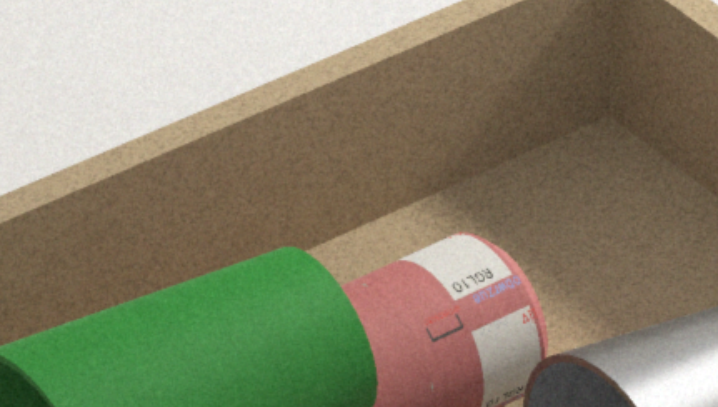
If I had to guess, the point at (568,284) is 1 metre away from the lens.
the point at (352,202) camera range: 1.8 metres.
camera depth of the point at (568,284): 1.7 metres.
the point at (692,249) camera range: 1.7 metres.
